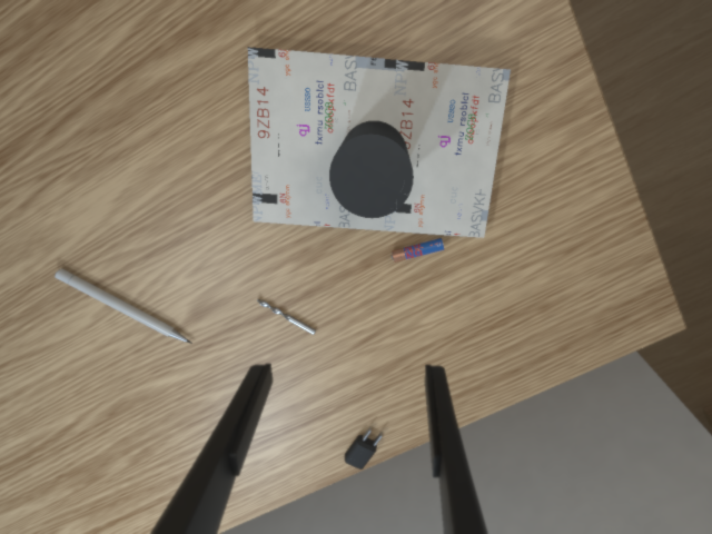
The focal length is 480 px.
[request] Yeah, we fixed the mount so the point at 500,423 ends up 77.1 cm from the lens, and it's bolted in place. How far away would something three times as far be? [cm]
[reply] 231.3
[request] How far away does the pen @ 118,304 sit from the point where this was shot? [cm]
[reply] 44.2
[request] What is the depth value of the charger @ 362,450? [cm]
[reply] 48.1
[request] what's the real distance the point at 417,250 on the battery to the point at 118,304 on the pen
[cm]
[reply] 26.6
